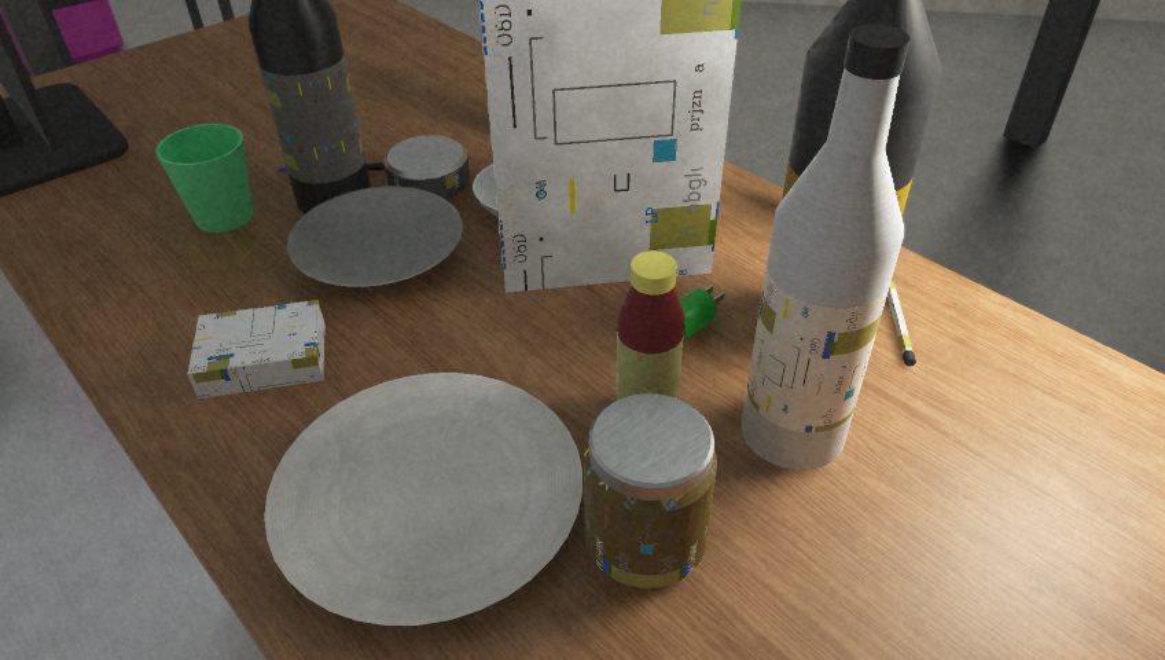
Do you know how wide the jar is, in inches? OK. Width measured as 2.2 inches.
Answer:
The answer is 2.2 inches.
